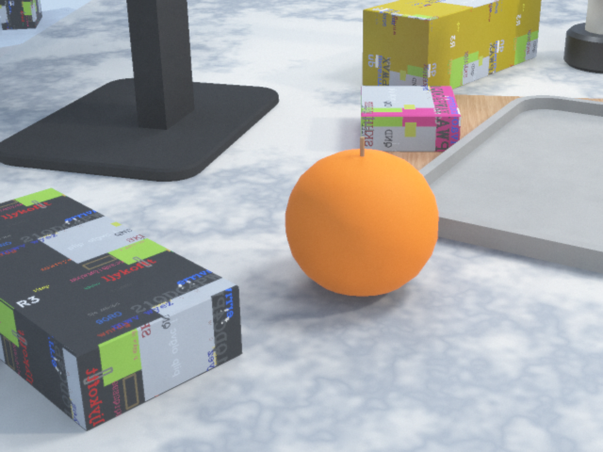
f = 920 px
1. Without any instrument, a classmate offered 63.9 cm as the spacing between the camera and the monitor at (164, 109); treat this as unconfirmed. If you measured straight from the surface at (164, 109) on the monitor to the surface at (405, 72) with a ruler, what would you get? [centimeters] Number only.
23.2
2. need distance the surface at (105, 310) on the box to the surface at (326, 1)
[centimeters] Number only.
91.4
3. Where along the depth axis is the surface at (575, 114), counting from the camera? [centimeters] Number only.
76.7
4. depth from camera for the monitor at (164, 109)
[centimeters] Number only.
72.5
